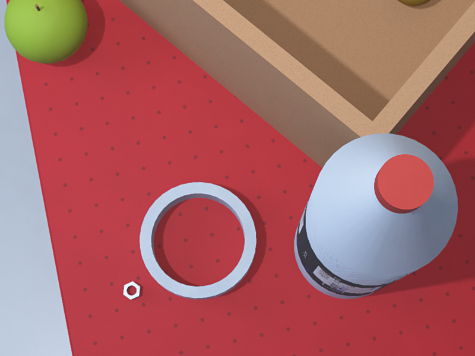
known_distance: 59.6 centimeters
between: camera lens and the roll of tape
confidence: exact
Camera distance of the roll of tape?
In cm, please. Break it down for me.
Distance ≈ 59.6 cm (as stated)
There's nothing to calculate: the depth is 59.6 cm.
